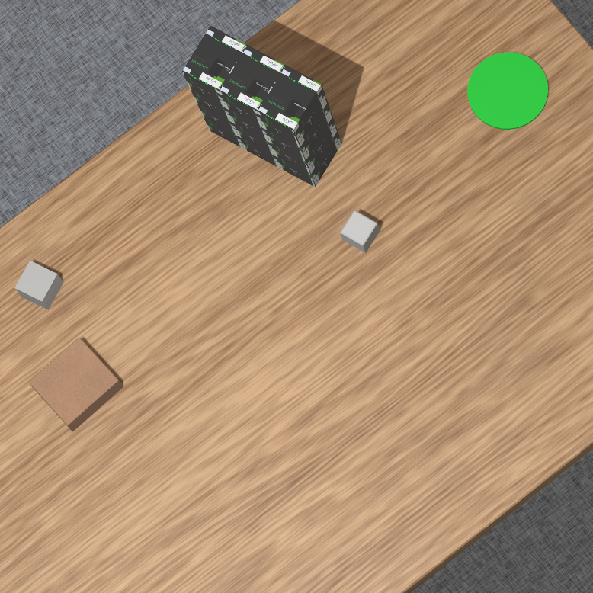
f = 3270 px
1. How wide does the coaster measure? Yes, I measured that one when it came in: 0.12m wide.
0.12m, going by the figure you gave.
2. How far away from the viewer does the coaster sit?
Depth: 4.89m.
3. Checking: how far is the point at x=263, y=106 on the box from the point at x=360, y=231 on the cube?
It comes to 0.28m.
